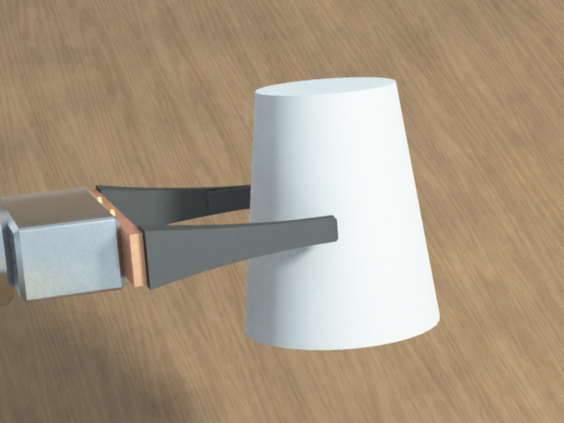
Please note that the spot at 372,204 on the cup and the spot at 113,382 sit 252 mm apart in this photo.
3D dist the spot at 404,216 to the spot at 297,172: 45 mm
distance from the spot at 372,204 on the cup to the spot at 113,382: 252 mm
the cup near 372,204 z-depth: 573 mm
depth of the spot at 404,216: 583 mm
